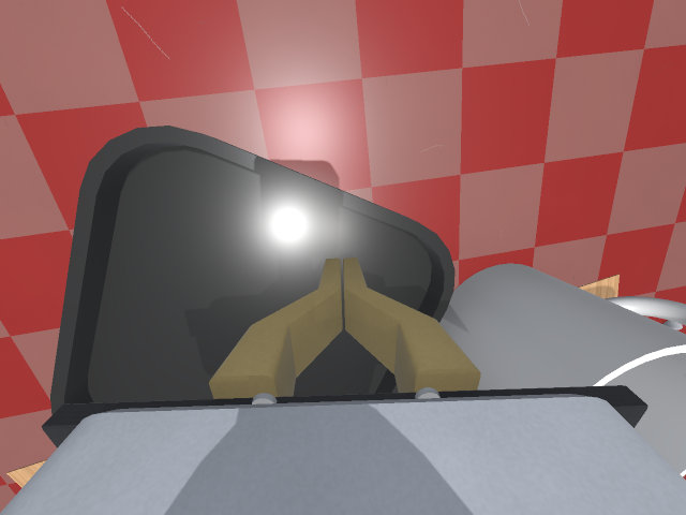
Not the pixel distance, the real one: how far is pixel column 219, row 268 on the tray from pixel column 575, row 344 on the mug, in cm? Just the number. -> 14.9
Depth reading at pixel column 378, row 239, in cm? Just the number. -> 13.7
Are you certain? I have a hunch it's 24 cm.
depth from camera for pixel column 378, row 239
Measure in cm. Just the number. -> 13.7
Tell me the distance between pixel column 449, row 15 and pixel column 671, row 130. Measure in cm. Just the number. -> 13.8
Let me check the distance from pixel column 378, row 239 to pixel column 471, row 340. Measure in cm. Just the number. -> 6.6
